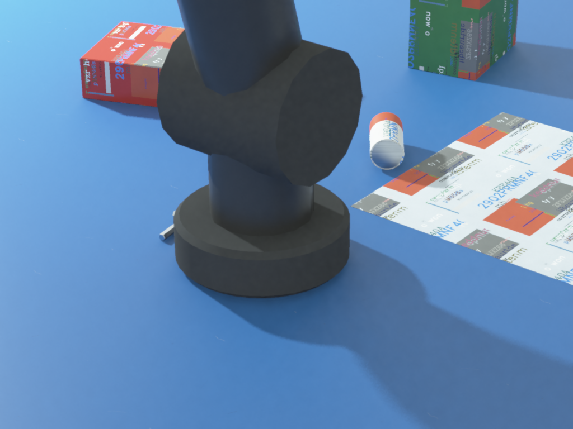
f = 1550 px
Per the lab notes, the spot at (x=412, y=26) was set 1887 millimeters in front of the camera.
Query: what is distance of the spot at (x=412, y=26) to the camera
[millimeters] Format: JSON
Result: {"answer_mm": 1887}
